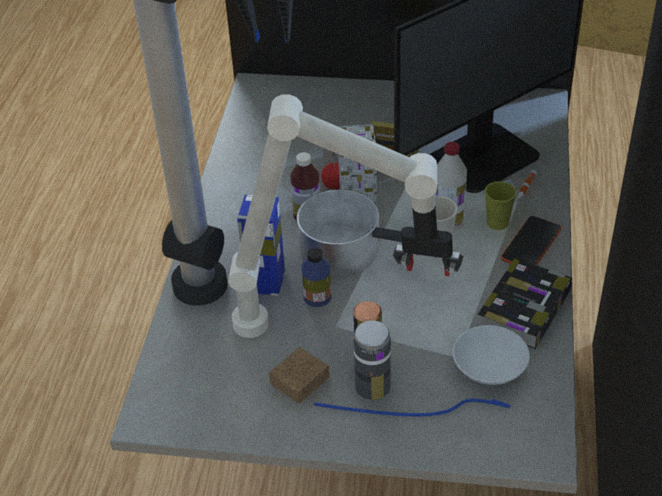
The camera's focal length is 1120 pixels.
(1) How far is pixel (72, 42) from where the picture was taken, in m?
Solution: 4.74 metres
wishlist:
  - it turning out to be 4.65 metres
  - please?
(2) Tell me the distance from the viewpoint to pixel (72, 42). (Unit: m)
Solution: 4.74 metres
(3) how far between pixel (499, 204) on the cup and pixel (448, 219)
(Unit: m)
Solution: 0.13 metres
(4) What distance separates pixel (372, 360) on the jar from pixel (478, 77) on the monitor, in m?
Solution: 0.73 metres
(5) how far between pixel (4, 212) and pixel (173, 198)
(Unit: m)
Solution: 2.03 metres
